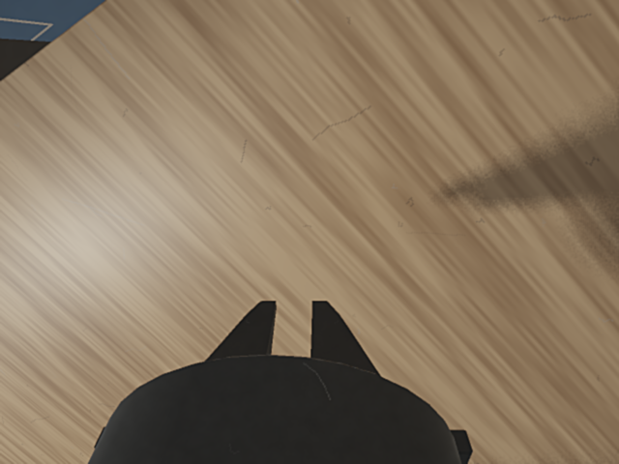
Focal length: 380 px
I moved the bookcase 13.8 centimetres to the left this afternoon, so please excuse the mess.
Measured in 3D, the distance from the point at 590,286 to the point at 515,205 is 5 centimetres.
